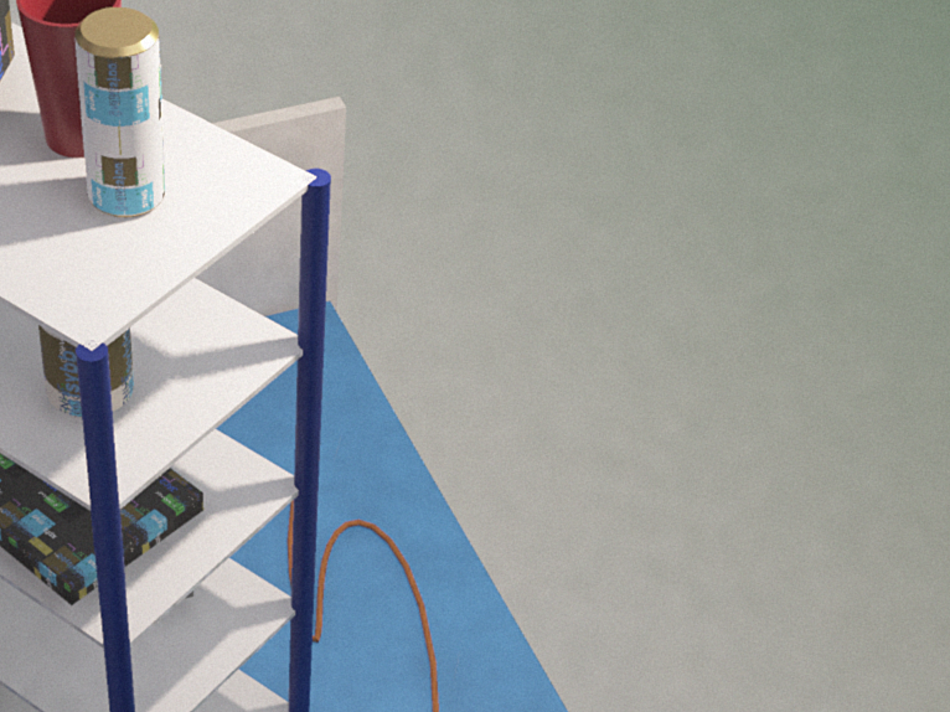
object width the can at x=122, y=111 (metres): 0.051
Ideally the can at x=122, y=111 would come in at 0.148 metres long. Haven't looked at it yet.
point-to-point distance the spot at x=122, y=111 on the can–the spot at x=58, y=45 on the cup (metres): 0.075
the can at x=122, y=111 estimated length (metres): 0.139
